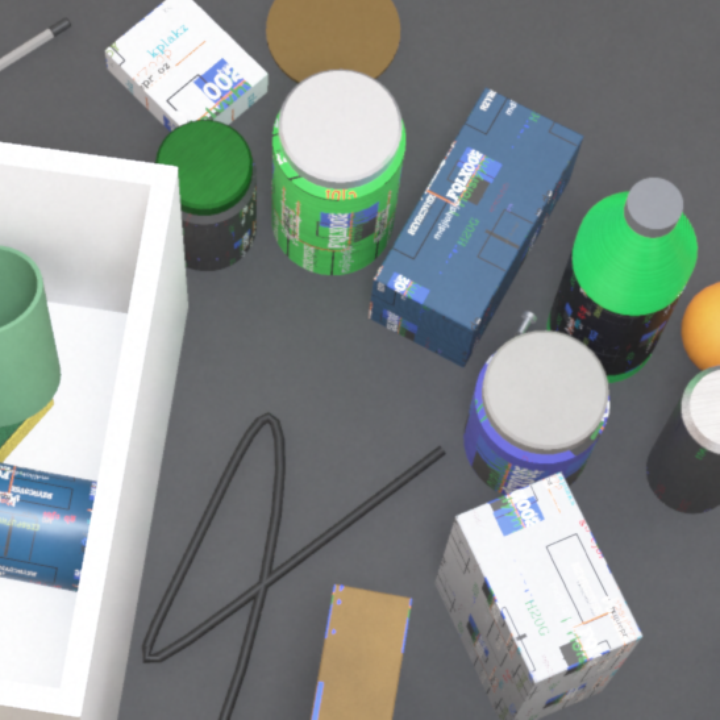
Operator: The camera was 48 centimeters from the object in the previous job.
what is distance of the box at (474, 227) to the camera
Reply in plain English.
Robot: Roughly 140 centimeters from the viewpoint.
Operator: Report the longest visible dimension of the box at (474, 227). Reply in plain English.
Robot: 16 centimeters, roughly.
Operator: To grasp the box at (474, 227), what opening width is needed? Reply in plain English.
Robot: I'd estimate 7 centimeters.
